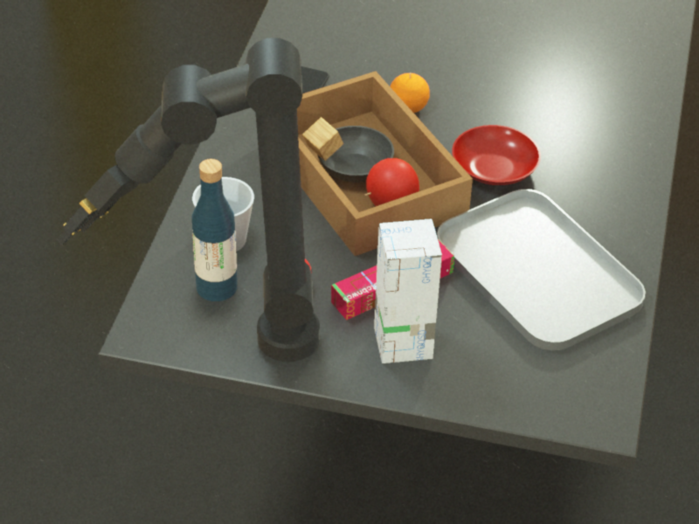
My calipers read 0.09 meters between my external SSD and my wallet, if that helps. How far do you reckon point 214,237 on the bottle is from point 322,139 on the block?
0.31 meters
